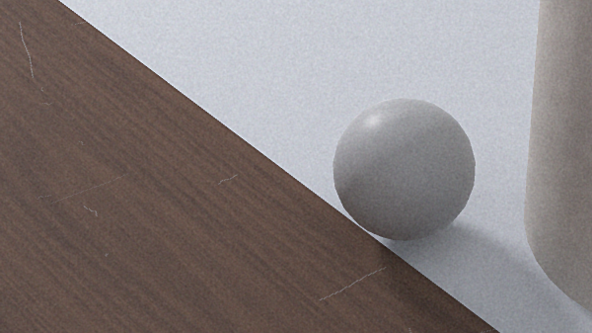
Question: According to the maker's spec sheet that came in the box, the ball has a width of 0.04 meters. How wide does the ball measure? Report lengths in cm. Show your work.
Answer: Actual size = 4.0 cm (your figure)
So the width is 4.0 cm.
